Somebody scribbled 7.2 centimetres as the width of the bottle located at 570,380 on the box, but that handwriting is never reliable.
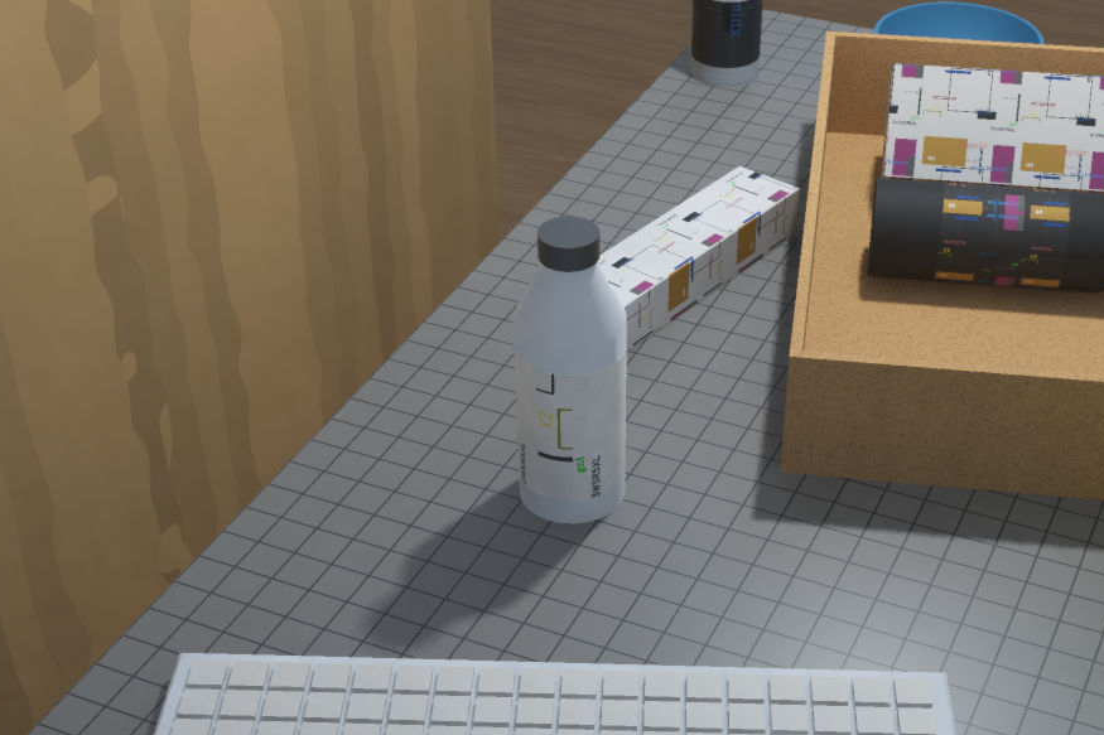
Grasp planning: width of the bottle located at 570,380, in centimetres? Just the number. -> 5.4
